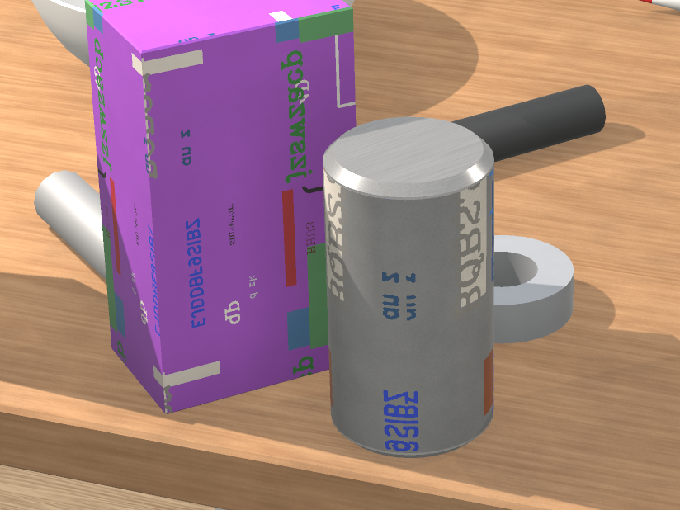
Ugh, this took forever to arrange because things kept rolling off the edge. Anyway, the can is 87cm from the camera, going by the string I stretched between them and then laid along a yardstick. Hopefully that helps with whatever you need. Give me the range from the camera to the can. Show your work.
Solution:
Distance = 87.0 cm (from the question)
There's nothing to calculate: the depth is 87.0 cm.
